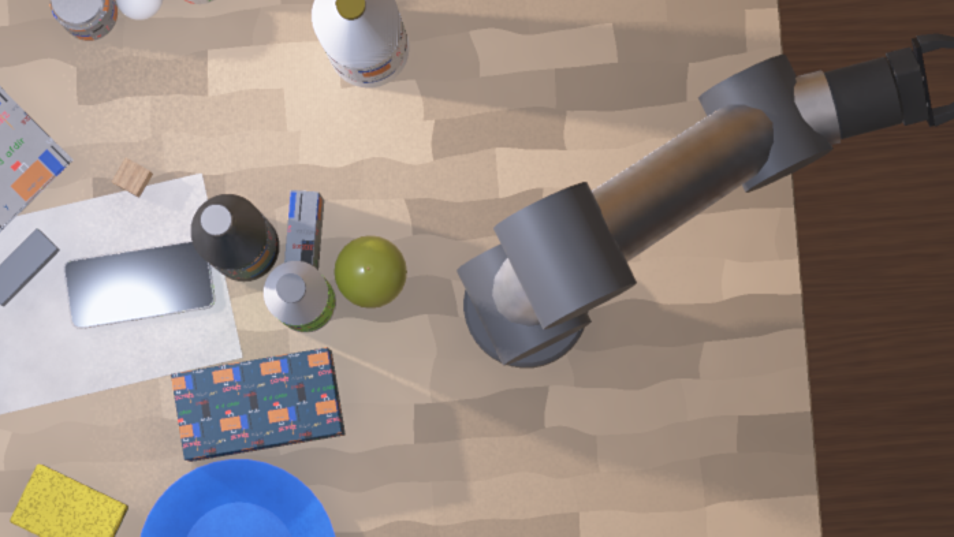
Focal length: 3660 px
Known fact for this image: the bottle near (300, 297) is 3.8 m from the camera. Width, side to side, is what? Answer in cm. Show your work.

Depth = 380.0 cm, as given
Edge pixels: (278, 319), (321, 275)
Size in the image = √((321 − 278)² + (319 − 275)²) = 62 px
Physical size = depth × size in the image / focal length = 380.0 × 62 / 3660 = 6.4 cm
